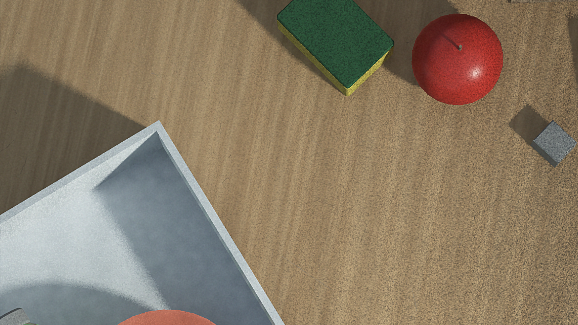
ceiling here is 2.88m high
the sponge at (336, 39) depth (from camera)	1.79m
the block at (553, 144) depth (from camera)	1.79m
